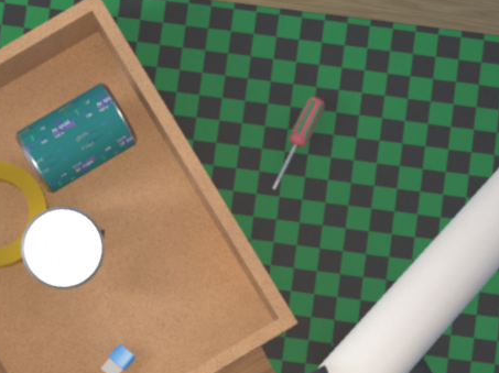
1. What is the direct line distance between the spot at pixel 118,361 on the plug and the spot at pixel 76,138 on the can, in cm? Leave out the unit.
24
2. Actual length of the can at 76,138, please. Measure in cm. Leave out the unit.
11
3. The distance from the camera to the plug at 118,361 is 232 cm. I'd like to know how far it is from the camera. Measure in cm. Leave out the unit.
232
